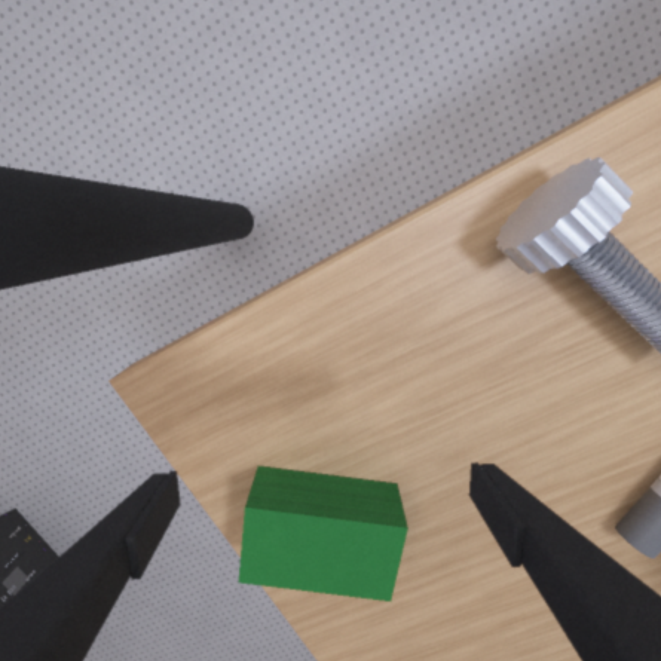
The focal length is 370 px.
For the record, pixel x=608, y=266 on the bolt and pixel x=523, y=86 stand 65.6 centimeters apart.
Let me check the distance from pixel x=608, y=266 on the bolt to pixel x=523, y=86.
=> 65.6 centimeters
